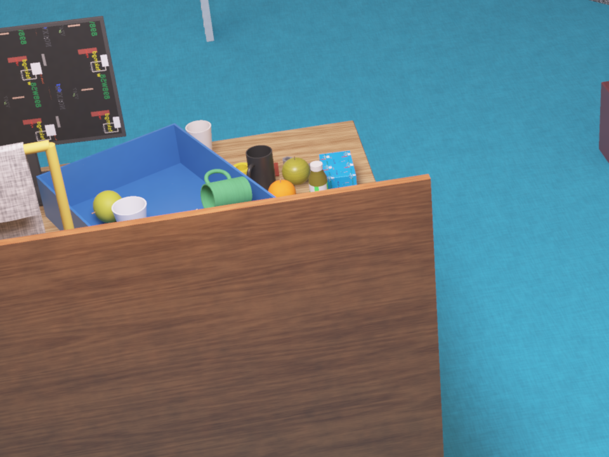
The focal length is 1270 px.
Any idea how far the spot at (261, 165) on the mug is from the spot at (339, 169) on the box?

0.2 metres.

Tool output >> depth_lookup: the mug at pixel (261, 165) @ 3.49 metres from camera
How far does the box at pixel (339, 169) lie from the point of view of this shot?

3.48 metres.

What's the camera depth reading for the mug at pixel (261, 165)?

3.49 metres.

